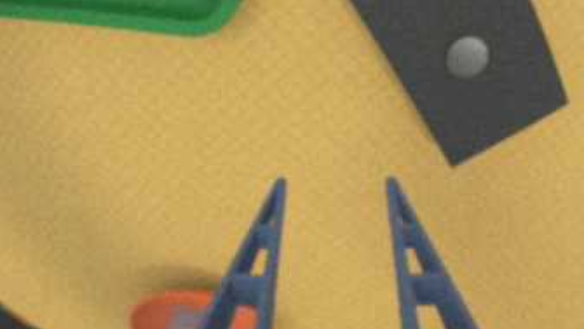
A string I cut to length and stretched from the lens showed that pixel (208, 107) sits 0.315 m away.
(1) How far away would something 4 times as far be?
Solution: 1.26 m
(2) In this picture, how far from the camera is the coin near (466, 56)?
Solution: around 0.249 m
